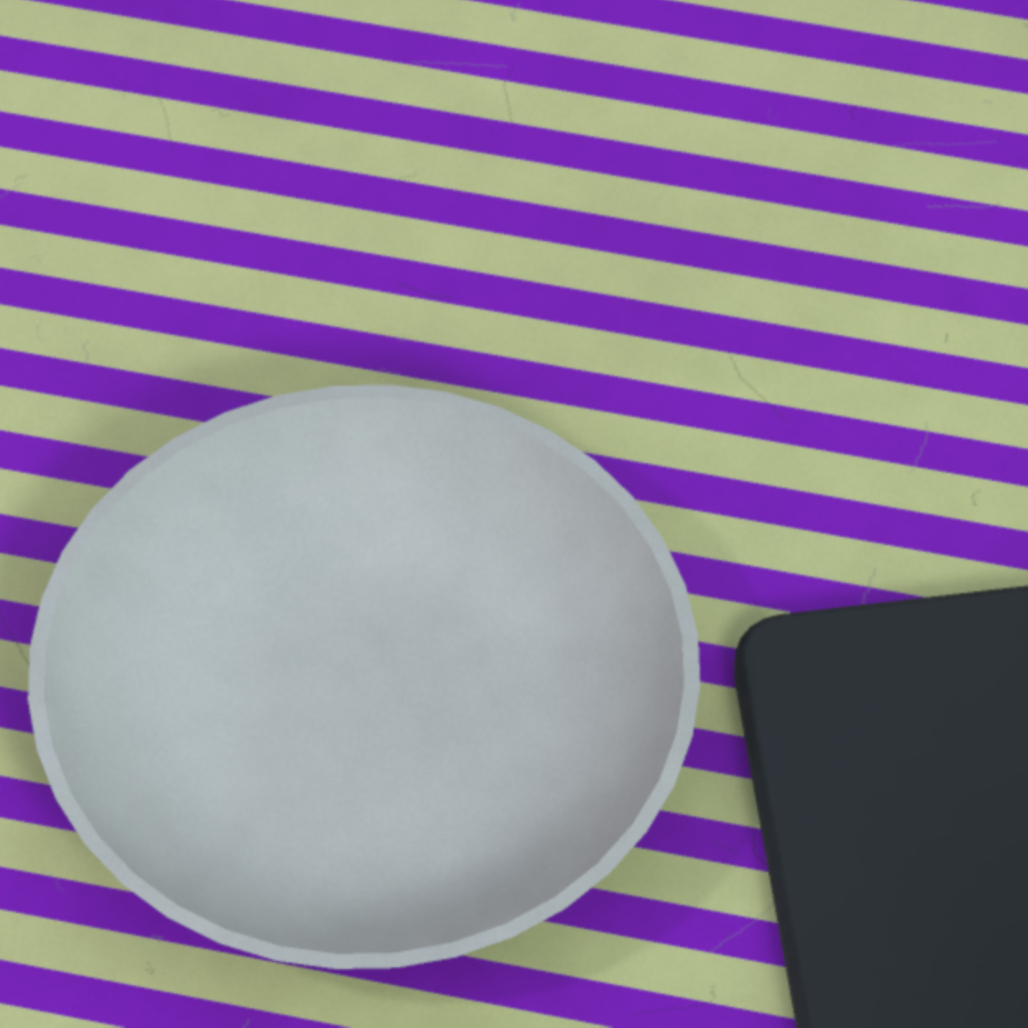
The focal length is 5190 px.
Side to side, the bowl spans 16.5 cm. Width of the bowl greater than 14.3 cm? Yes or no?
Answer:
Yes
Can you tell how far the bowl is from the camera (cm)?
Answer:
About 131.2 cm
